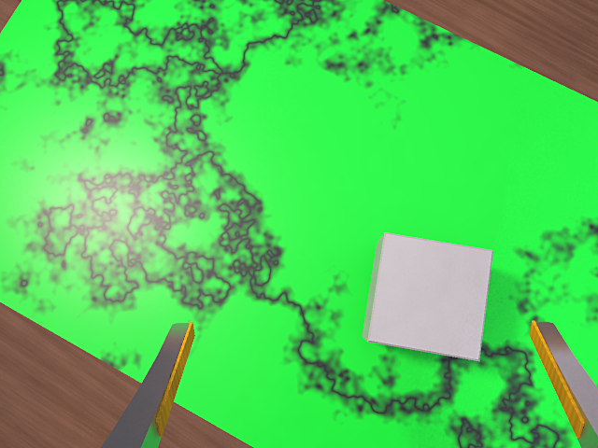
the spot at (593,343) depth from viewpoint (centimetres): 30.9
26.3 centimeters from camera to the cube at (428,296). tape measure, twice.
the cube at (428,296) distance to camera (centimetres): 26.3
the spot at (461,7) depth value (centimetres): 34.1
